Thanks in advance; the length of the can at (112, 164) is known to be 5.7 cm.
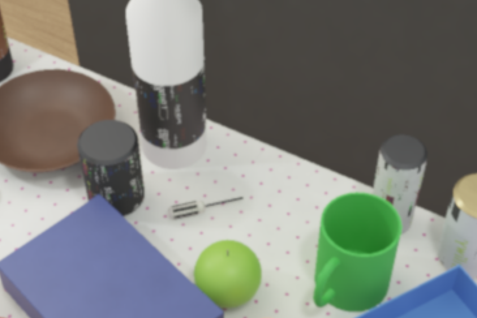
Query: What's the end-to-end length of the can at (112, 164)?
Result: 5.7 cm.
